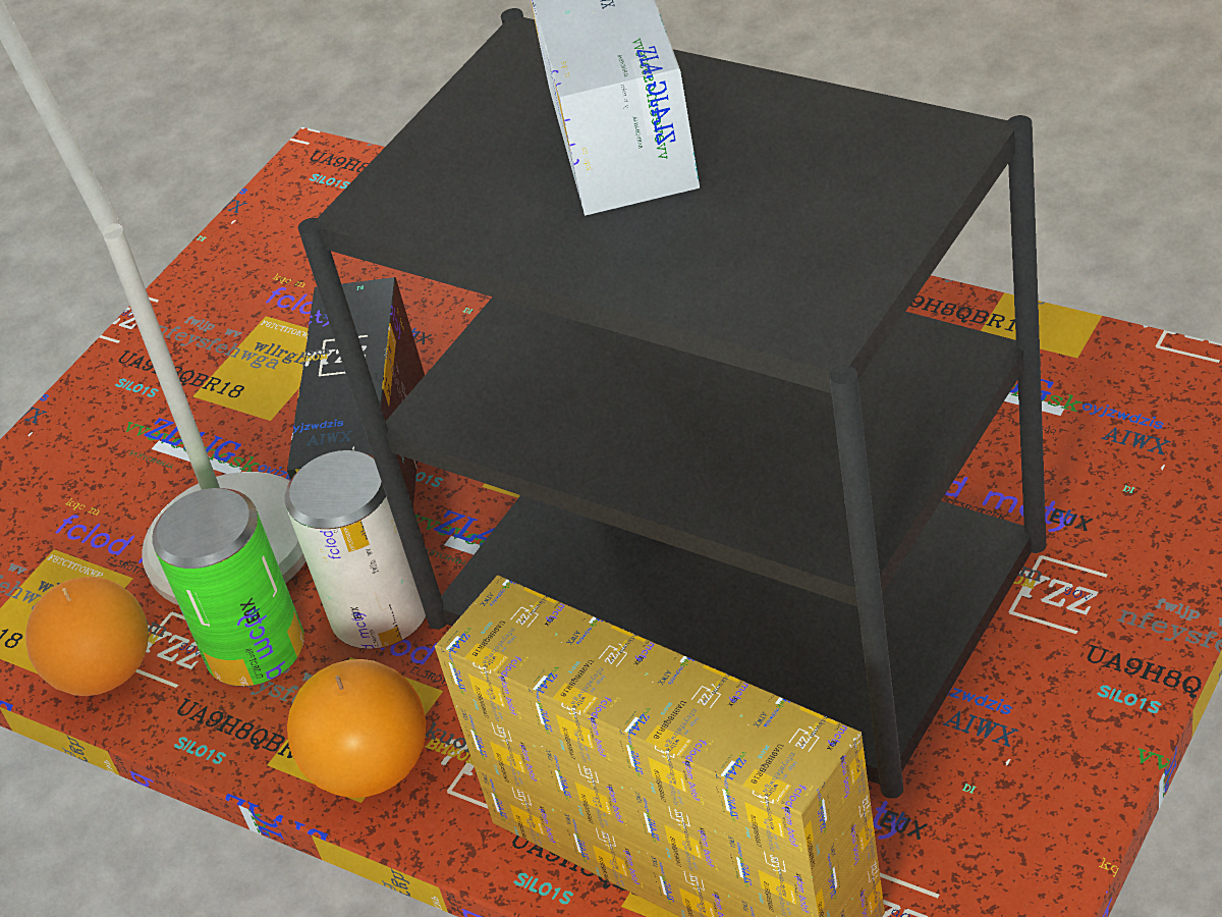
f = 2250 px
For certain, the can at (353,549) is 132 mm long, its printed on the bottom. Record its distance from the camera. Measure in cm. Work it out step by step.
True span ~ 13.2 cm (as stated)
Opposite edges: (320, 455), (384, 647)
Apparent span = sqrt((384 - 320)**2 + (647 - 455)**2) = 202 px
Depth = focal length * true span / apparent span = 2250 * 13.2 / 202 = 147.0 cm
